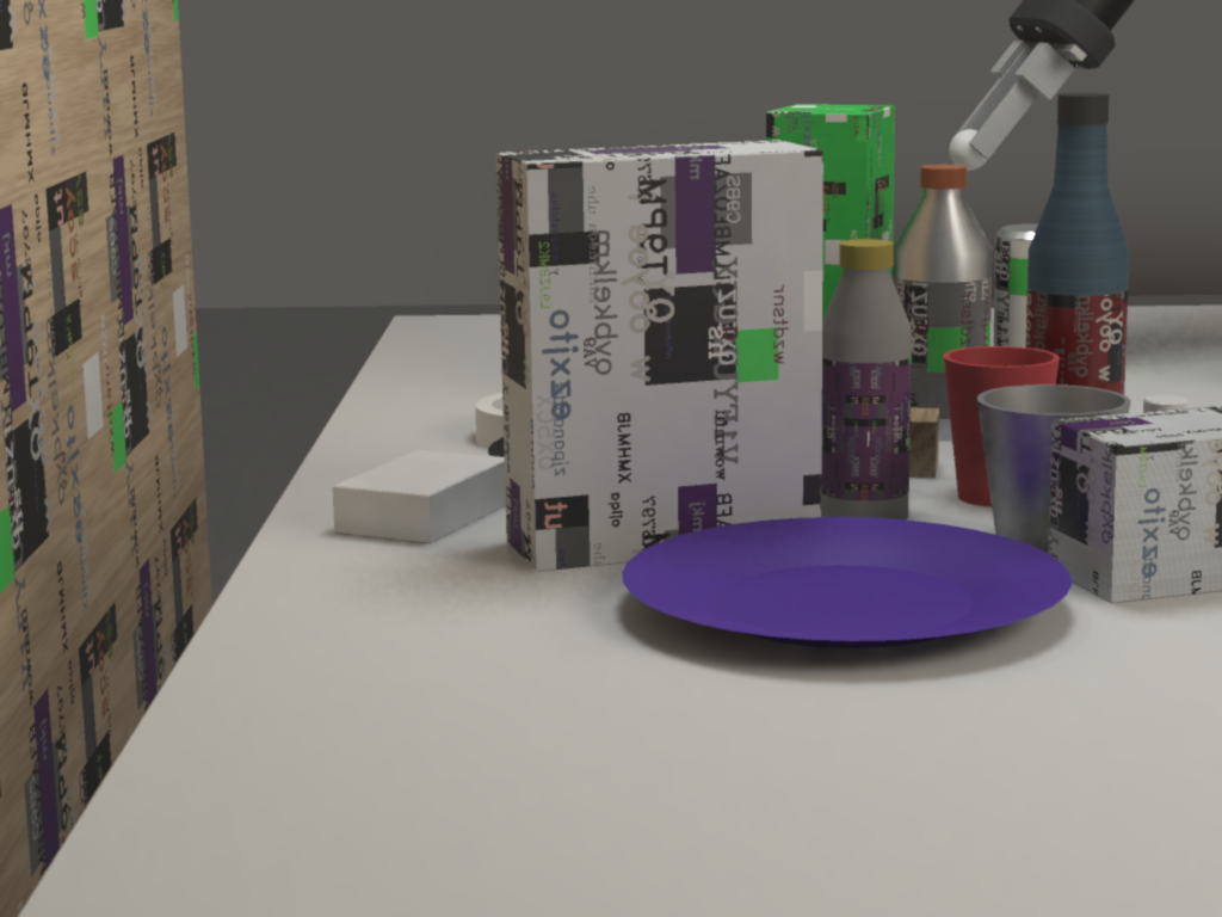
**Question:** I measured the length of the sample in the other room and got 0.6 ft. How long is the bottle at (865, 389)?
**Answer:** 0.5 ft.

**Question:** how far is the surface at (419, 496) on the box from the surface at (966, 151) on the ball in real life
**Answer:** 1.9 ft.

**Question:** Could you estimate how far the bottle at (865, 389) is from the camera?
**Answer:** 4.2 ft.

